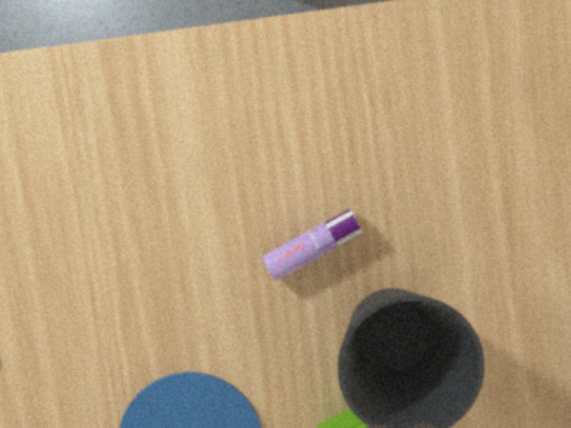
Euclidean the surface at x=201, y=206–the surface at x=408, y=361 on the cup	172 millimeters
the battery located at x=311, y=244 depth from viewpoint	461 millimeters
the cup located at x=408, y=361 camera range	484 millimeters
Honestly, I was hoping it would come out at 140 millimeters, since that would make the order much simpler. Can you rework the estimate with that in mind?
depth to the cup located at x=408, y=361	484 millimeters
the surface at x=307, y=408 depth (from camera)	492 millimeters
